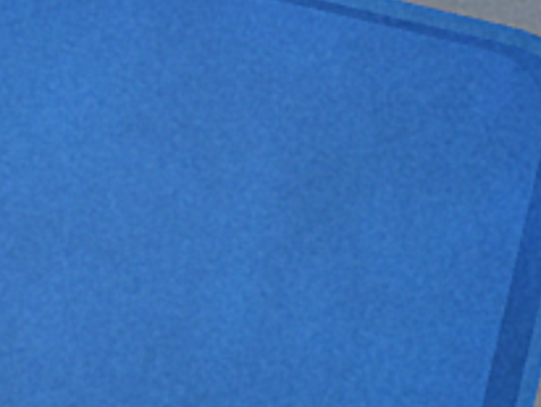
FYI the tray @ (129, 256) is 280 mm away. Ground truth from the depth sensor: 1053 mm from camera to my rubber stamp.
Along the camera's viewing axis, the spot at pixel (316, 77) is 274 mm out.
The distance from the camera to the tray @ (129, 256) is 280 mm.
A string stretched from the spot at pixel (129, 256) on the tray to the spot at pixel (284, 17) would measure 99 mm.
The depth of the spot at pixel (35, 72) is 269 mm.
